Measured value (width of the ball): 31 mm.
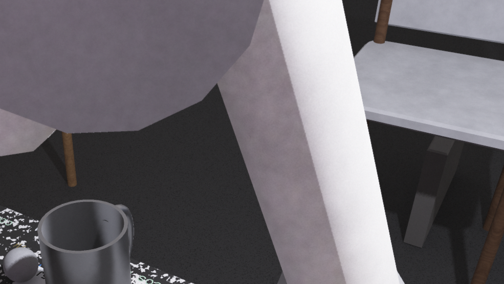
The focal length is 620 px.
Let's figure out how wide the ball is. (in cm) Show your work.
Physical size ≈ 3.1 cm (from the question)
So the width is 3.1 cm.
